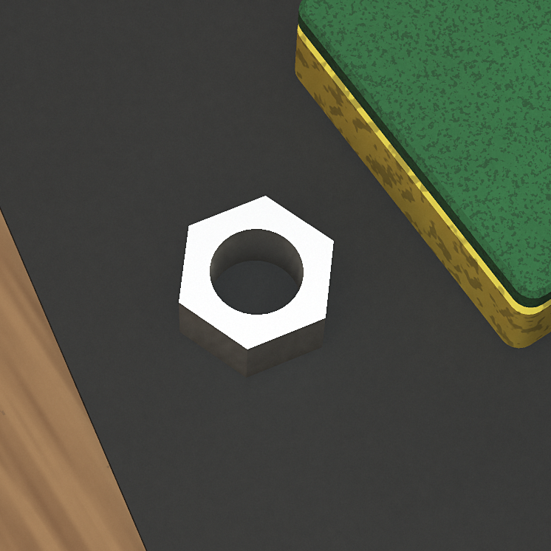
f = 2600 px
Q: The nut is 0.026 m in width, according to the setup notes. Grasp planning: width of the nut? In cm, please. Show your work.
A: True span = 2.6 cm (given)
Answer: 2.6 cm
